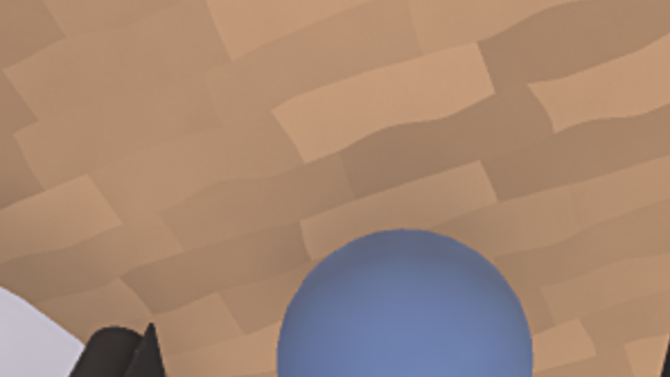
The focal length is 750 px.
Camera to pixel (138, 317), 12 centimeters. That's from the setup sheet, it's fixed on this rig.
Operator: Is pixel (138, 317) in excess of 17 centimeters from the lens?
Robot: no
